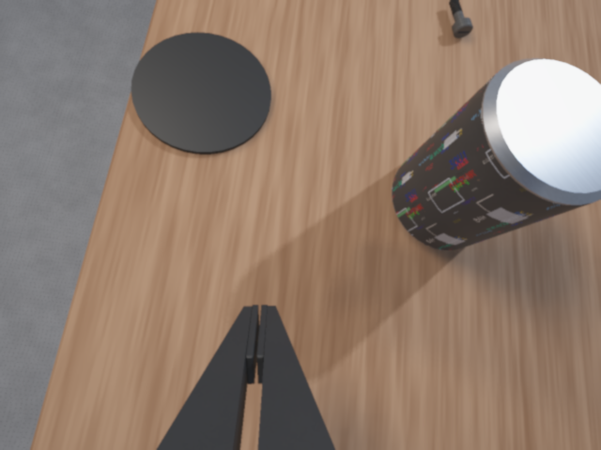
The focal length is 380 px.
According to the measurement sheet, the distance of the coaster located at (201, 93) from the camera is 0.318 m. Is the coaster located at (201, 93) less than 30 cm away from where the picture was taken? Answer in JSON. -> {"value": false}
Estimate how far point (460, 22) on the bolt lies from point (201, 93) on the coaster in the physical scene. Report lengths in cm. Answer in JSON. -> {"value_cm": 25.9}
